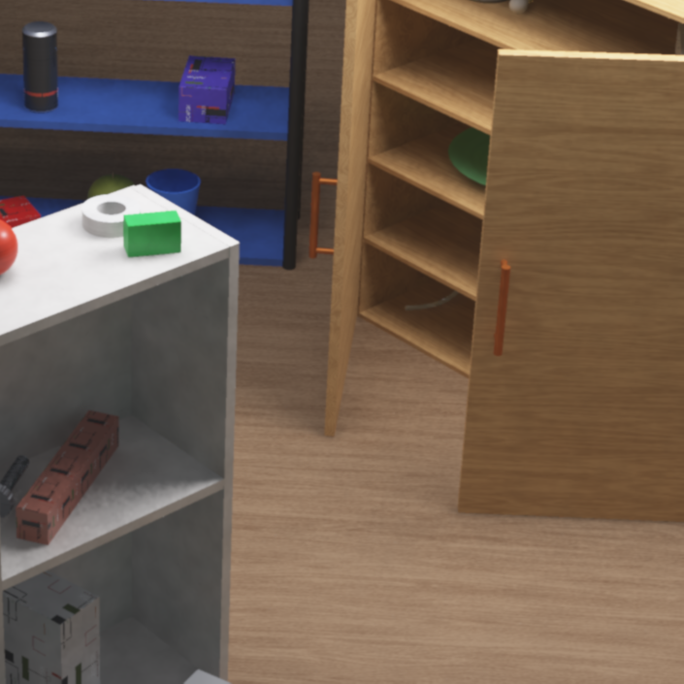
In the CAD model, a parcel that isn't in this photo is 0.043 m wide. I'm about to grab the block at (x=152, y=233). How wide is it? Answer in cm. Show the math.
Distance ≈ 231.2 cm
Opposite edges: (123, 236), (180, 231)
Size in the image = √((180 − 123)² + (236 − 231)²) = 57 px
Focal length ≈ 2250 px
Physical size = distance × size in the image ÷ focal length = 231.2 × 57 ÷ 2250 = 5.9 cm
